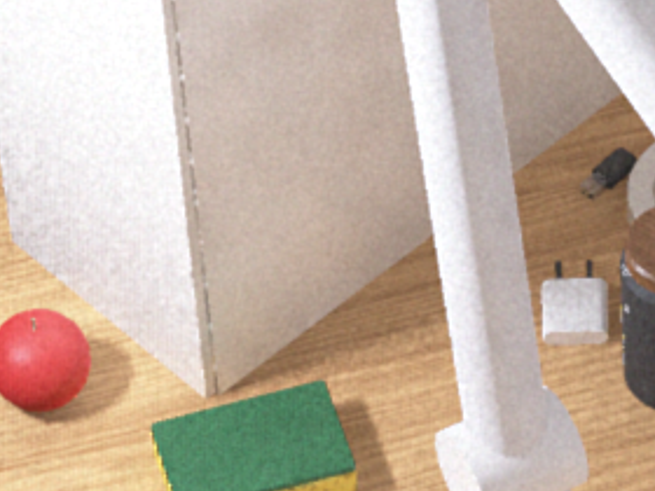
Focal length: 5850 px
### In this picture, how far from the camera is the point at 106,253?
3.55 metres

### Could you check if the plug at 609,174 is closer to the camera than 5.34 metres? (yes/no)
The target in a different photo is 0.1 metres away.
Yes

